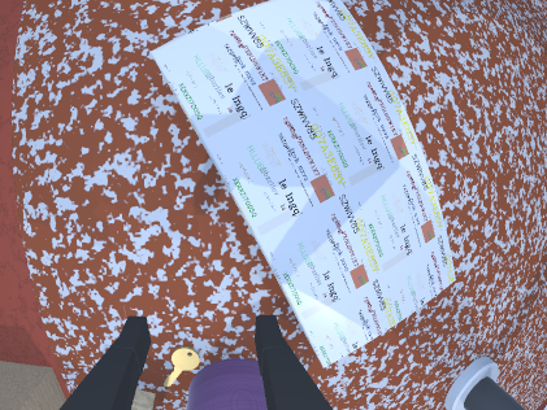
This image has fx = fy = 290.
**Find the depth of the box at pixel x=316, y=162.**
Approximately 15.2cm.

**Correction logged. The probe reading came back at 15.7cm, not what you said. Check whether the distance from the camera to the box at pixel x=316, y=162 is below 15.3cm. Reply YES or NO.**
NO.

